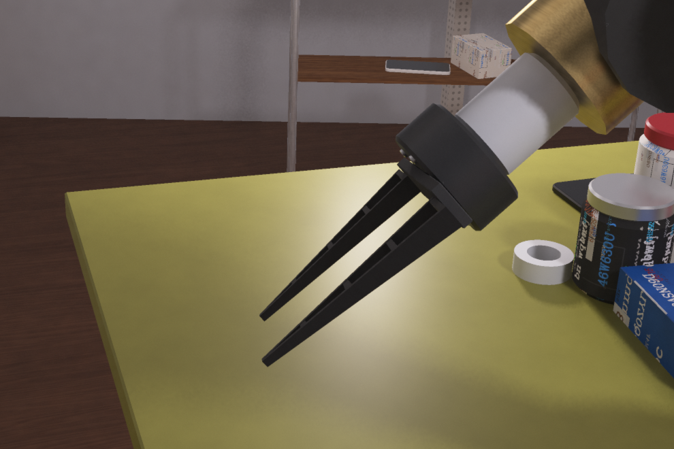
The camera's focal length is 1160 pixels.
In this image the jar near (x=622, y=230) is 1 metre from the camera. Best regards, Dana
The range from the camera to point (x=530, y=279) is 1.07 metres.
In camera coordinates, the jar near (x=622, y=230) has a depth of 1 metre.
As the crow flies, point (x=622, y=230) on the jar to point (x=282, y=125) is 3.09 metres.
